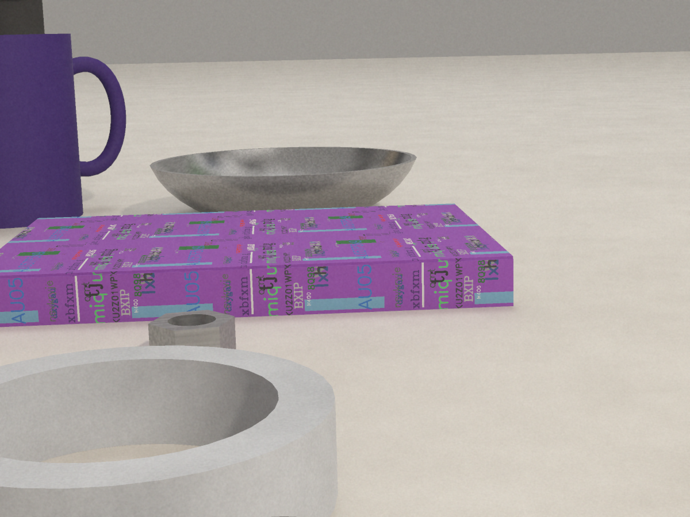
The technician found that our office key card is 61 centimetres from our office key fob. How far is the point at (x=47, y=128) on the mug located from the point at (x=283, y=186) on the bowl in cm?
16.5
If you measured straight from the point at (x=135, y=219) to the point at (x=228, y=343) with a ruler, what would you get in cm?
19.8
